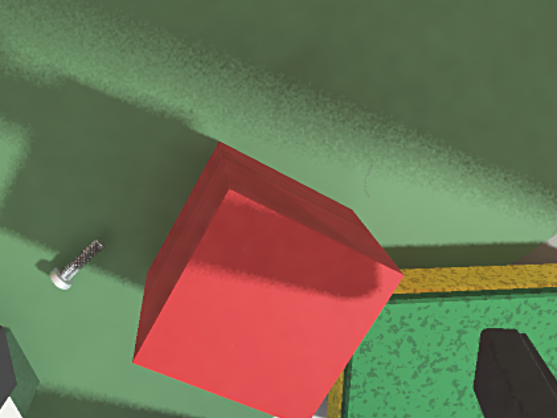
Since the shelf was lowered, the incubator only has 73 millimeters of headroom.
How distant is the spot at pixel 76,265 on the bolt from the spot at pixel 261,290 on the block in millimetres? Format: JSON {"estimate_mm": 71}
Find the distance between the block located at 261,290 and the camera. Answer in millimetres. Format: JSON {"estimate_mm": 145}
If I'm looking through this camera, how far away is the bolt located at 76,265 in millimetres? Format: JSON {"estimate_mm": 184}
